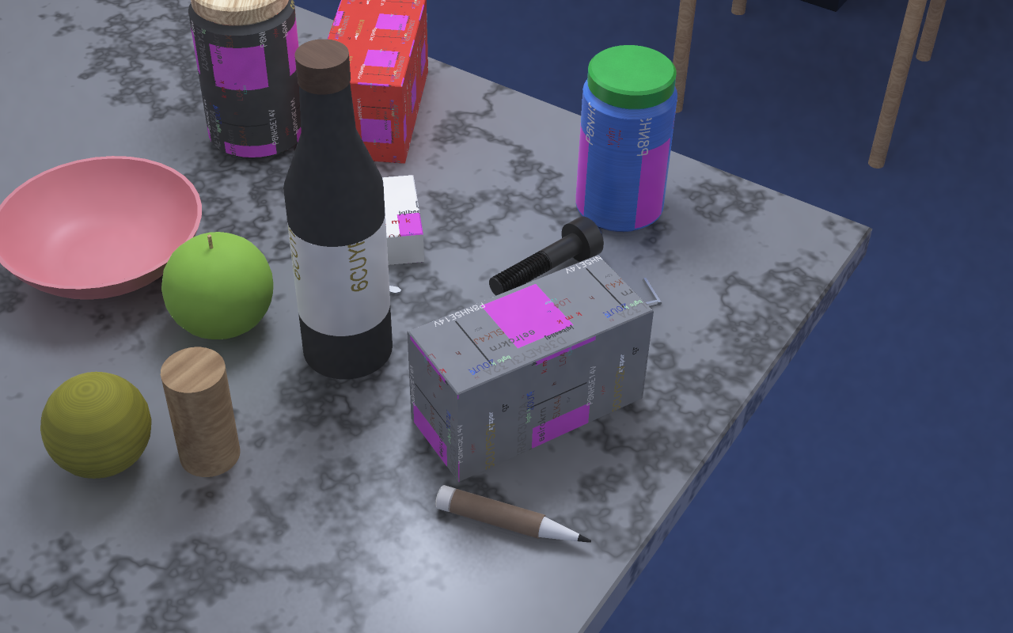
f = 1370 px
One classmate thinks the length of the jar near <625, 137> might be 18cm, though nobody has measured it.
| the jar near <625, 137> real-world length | 13cm |
